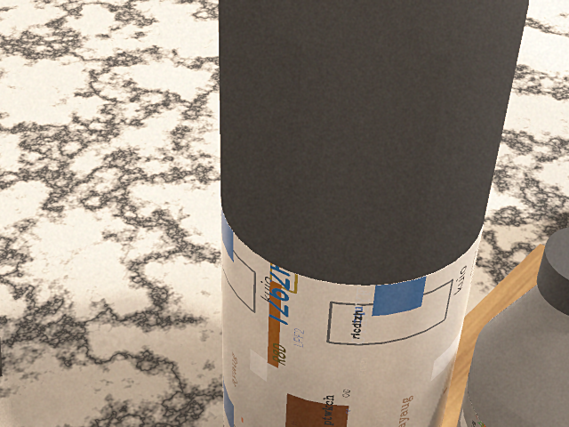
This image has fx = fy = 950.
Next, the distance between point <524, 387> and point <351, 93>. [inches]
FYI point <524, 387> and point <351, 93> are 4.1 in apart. 4.1 in
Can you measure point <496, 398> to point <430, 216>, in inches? 2.6 in
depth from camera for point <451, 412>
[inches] 15.3 in
